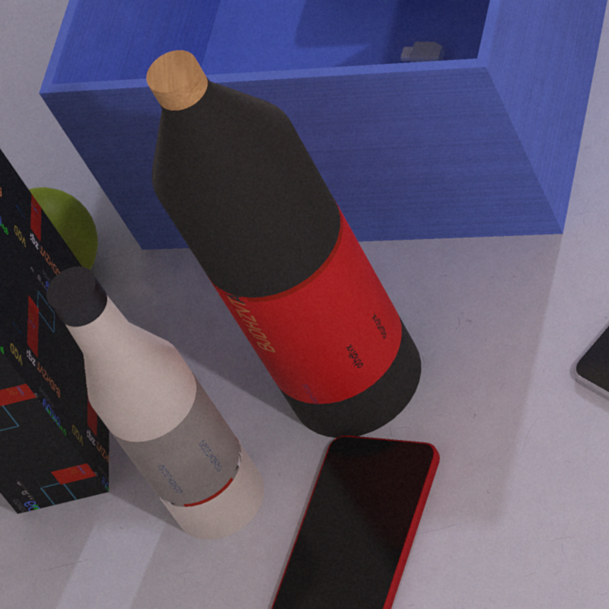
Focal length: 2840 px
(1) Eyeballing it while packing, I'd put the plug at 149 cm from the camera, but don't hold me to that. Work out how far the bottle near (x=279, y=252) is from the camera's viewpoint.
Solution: Depth: 163 cm.
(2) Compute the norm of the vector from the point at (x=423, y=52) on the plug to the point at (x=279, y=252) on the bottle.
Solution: Estimated: 34 cm.
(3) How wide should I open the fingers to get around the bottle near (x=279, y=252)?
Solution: Something like 9 cm.
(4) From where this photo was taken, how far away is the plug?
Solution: Close to 193 cm.
